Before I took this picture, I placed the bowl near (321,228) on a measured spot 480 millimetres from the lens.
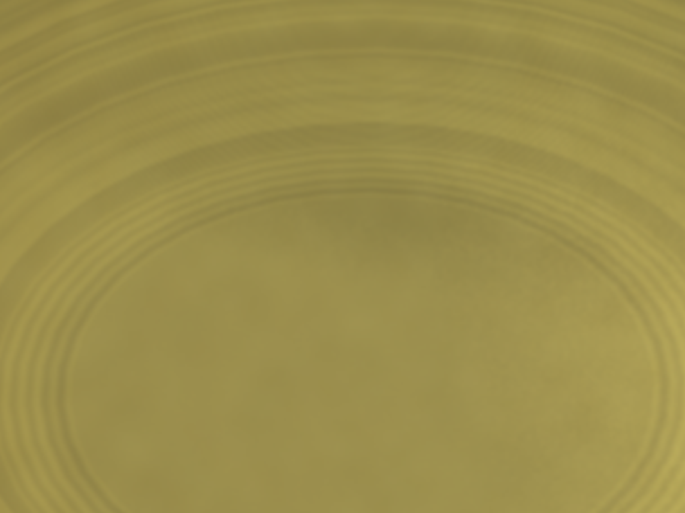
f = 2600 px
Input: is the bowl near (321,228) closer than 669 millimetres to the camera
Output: yes
